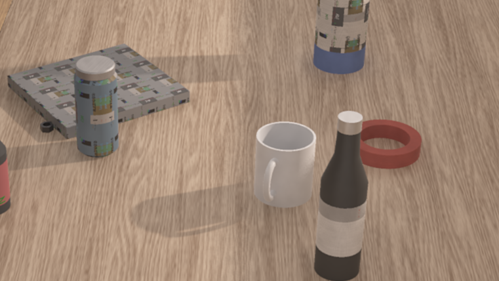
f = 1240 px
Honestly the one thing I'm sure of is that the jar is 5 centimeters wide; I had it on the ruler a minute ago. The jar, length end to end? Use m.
Around 0.12 m.

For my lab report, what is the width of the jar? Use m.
0.05 m.

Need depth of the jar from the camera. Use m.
Around 1.47 m.

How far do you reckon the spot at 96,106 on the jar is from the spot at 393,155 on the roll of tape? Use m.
Around 0.35 m.

